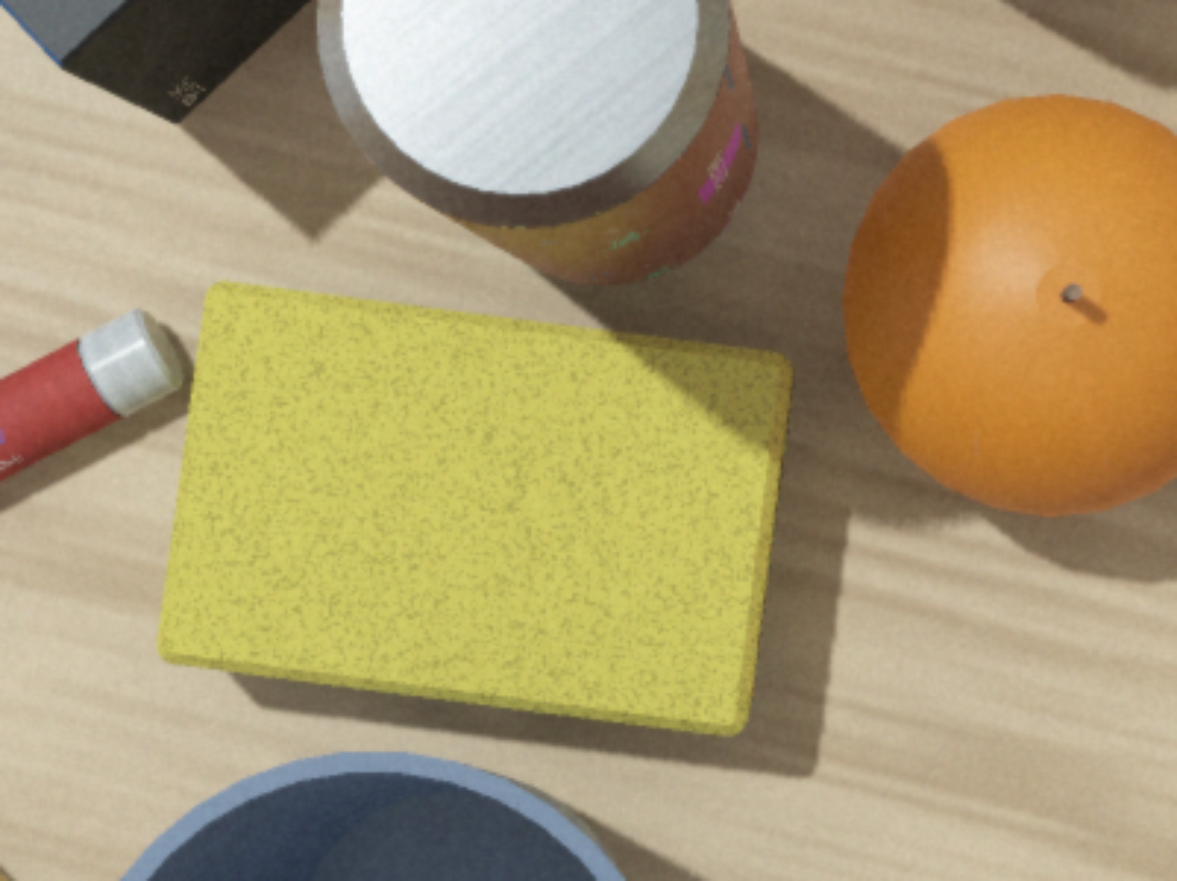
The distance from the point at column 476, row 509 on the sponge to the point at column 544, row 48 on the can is 12.2 centimeters.
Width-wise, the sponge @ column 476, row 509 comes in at 6.3 centimeters.
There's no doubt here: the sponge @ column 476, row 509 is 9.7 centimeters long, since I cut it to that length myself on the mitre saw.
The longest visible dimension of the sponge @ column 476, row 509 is 9.7 centimeters.
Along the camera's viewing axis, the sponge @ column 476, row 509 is 45.1 centimeters out.
